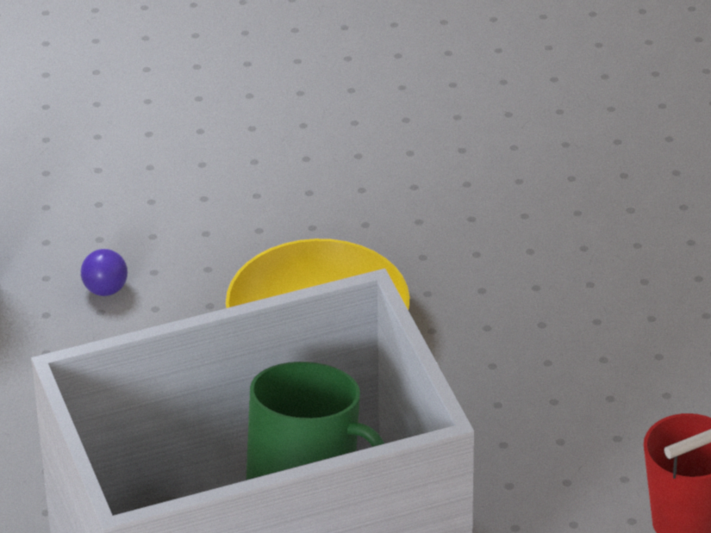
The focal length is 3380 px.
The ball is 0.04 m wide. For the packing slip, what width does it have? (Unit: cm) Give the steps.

Real span ≈ 4.0 cm (given)
So the width is 4.0 cm.
